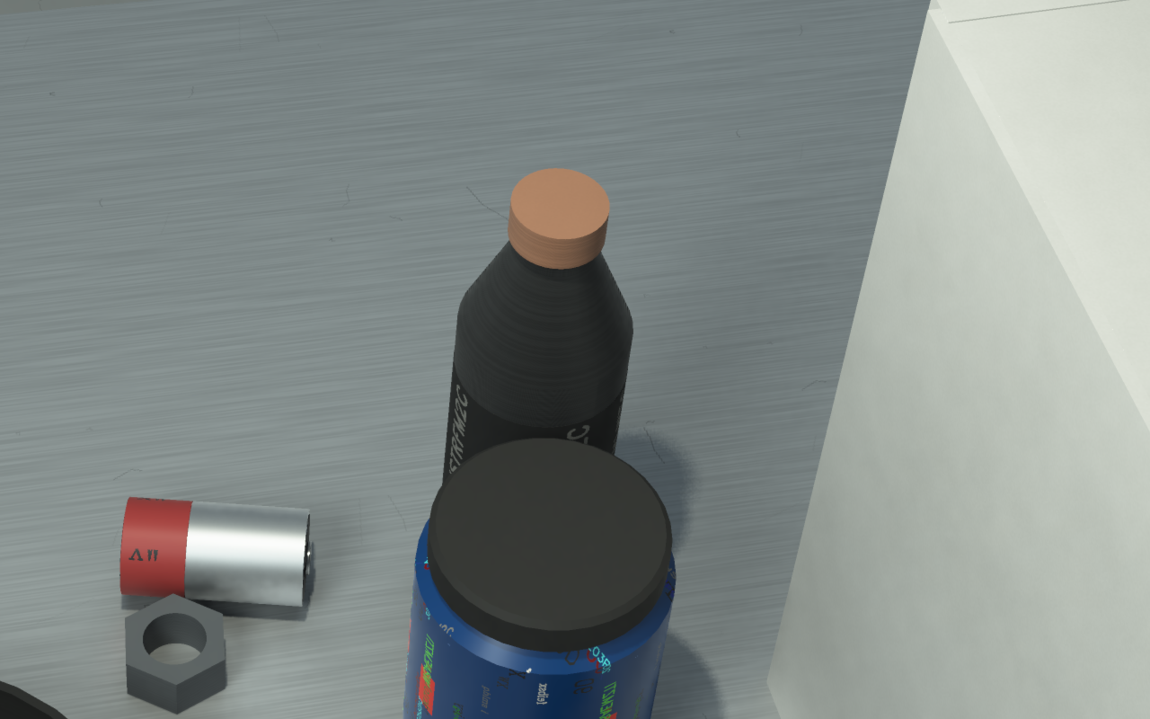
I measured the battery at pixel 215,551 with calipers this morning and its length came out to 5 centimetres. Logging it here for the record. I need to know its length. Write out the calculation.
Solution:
True size ≈ 5.0 cm (as stated)
No estimate is needed, so the answer is 5.0 cm.
